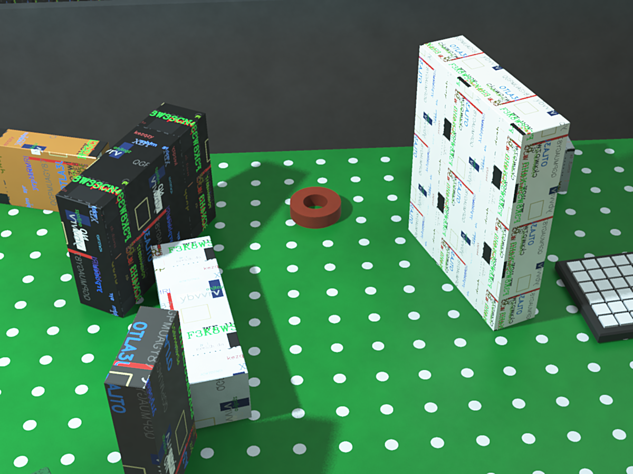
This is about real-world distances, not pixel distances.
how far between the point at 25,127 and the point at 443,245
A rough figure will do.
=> Approx. 81 centimetres
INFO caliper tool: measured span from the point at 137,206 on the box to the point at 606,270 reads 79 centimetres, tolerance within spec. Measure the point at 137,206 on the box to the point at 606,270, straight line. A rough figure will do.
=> 79 centimetres
